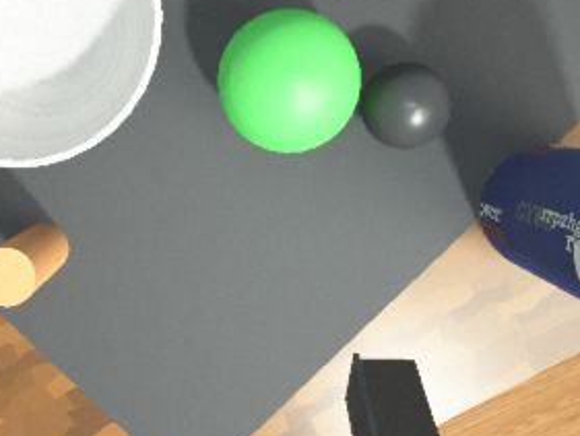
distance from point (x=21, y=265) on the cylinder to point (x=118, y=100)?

0.09 metres.

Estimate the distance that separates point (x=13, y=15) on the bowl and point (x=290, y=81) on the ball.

0.155 metres.

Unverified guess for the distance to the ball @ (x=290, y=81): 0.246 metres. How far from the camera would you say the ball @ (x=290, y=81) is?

0.253 metres.

